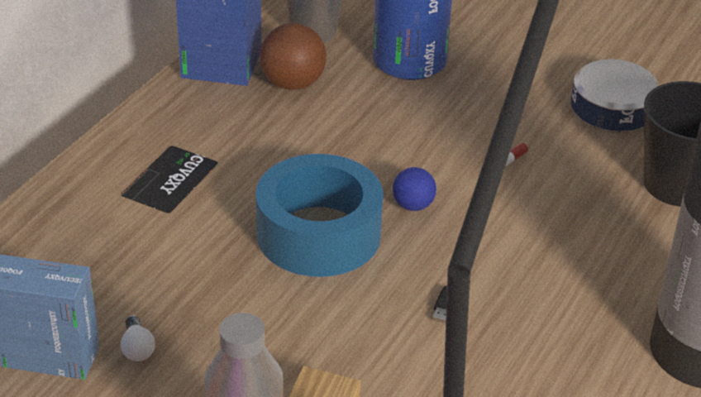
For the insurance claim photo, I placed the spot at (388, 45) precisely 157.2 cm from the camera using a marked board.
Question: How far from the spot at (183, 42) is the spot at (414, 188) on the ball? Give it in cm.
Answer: 34.6

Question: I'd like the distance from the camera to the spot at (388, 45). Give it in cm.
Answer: 157.2

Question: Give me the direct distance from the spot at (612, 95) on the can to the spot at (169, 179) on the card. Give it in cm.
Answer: 49

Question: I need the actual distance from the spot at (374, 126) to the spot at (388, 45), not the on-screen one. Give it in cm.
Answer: 10.5

